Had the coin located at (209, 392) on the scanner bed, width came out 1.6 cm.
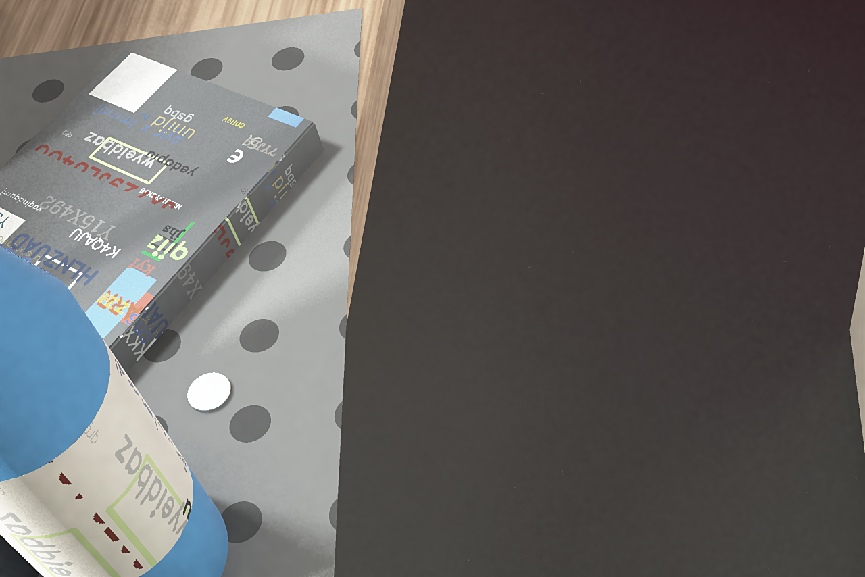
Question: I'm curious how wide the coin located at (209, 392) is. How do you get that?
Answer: Physical span = 1.6 cm (as stated)
So the width is 1.6 cm.
